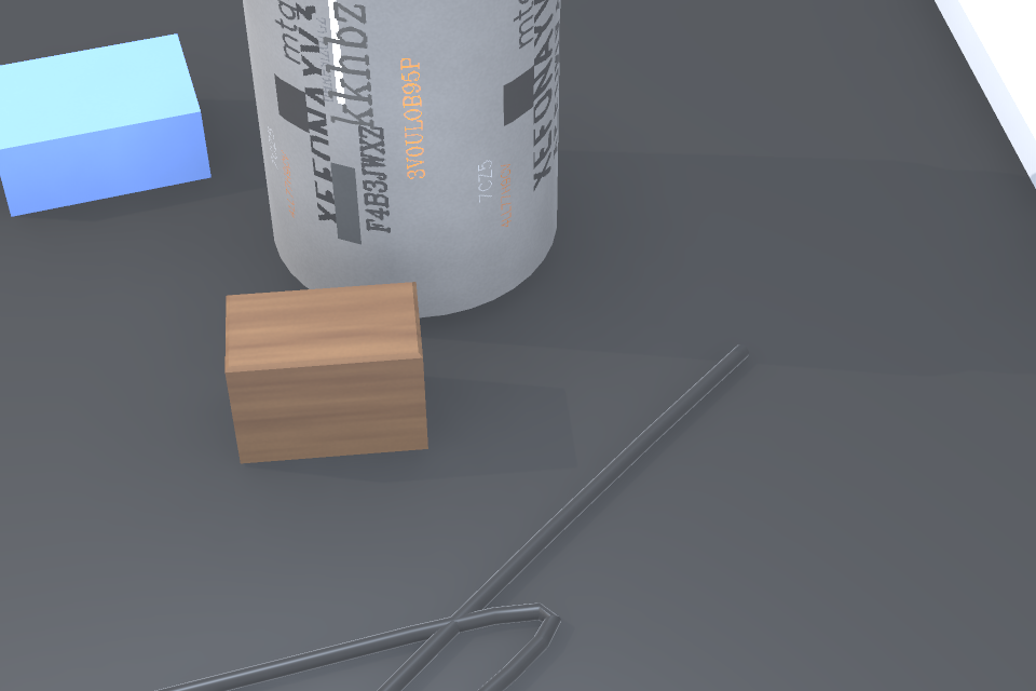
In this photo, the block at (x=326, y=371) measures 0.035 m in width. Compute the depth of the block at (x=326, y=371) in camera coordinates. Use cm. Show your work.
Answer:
True size = 3.5 cm (as stated)
Endpoints: (227, 379), (422, 365)
Apparent size = √((422 − 227)² + (379 − 365)²) = 196 px
Focal length ≈ 1840 px
Depth = focal length × true size / apparent size = 1840 × 3.5 / 196 = 32.9 cm
